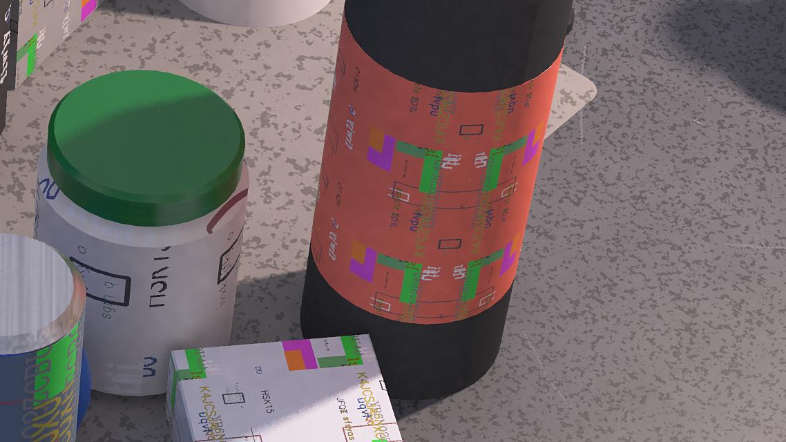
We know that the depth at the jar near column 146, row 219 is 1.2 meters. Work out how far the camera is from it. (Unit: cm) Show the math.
Distance ~ 120.0 cm (your figure)
No estimate is needed, so the answer is 120.0 cm.
